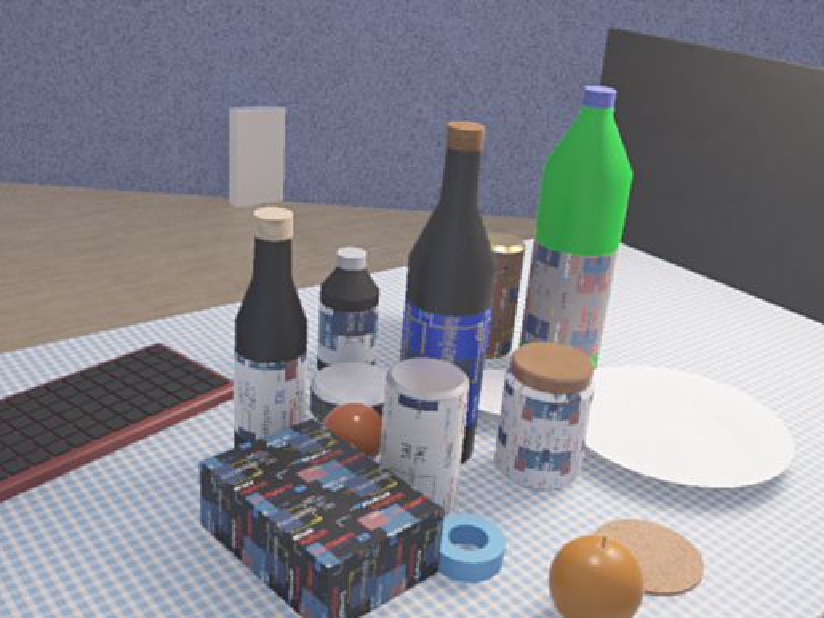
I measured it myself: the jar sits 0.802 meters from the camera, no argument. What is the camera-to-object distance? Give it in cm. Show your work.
Distance from the camera = 80.2 cm (from the question)
There's nothing to calculate: the depth is 80.2 cm.
